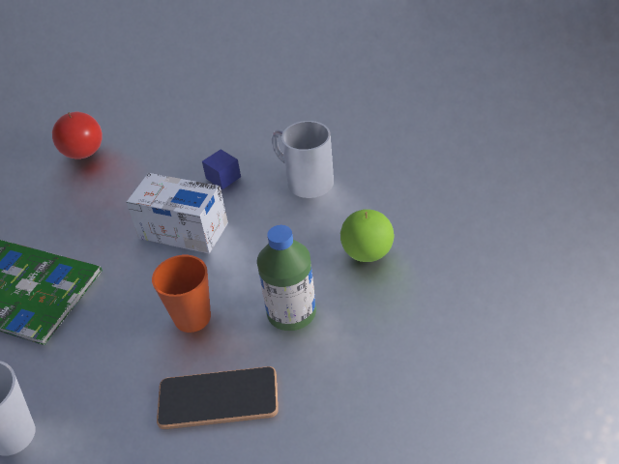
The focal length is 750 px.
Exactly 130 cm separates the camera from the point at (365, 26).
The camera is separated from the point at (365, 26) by 130 cm.
